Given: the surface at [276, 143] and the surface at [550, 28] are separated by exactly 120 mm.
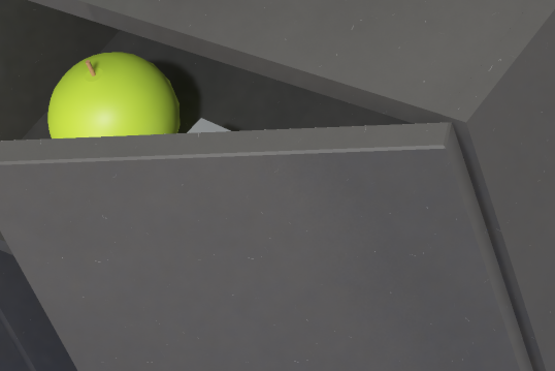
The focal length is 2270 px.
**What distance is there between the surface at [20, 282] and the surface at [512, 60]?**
Roughly 531 mm

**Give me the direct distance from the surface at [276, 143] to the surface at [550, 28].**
120 mm

